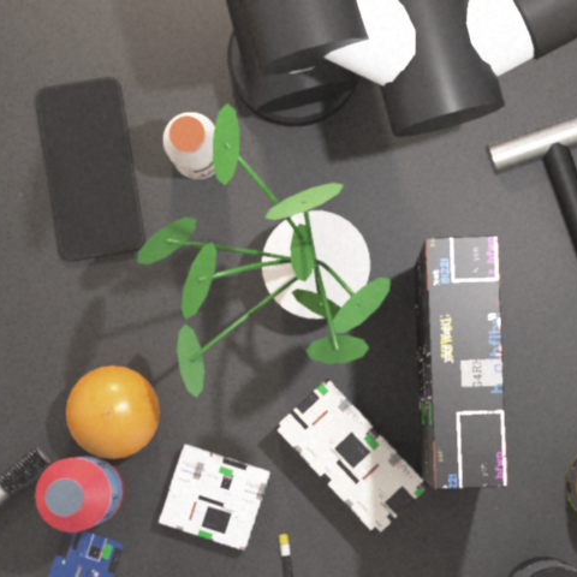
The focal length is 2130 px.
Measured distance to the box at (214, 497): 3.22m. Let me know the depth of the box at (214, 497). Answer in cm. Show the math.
Depth ~ 322.0 cm, as given
No estimate is needed, so the answer is 322.0 cm.
